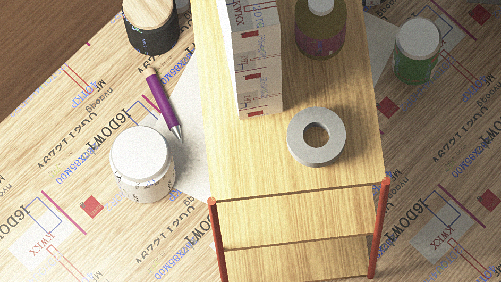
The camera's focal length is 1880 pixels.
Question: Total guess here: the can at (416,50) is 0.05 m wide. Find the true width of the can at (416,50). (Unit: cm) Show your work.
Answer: Distance from the camera ~ 267.5 cm
Edge pixels: (394, 46), (438, 55)
Size in the image = sqrt((438 - 394)**2 + (55 - 46)**2) = 45 px
Physical size = distance from the camera * size in the image / focal length = 267.5 * 45 / 1880 = 6.4 cm
